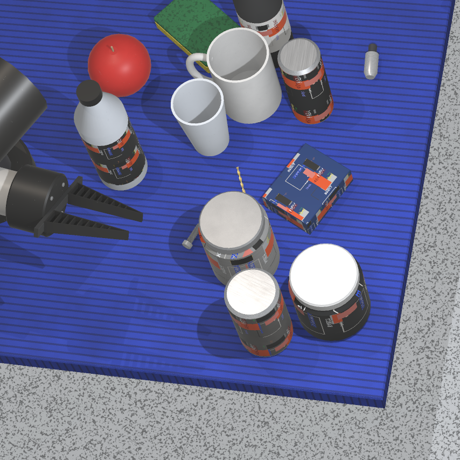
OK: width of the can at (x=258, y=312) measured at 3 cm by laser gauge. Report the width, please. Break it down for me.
Real size ≈ 3.0 cm (as stated)
Answer: 3.0 cm
